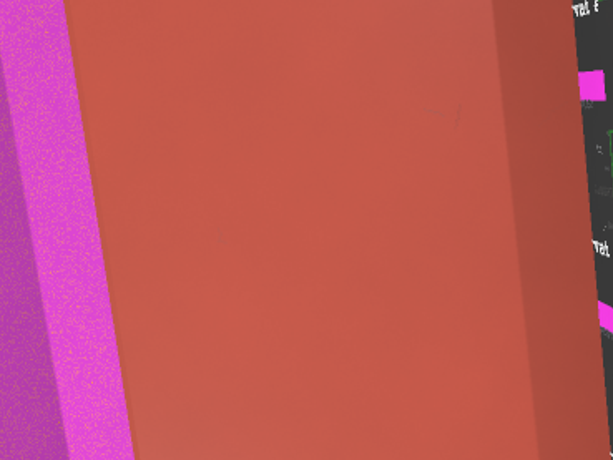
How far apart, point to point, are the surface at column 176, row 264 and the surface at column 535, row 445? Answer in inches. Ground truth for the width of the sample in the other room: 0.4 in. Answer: approximately 4.3 in
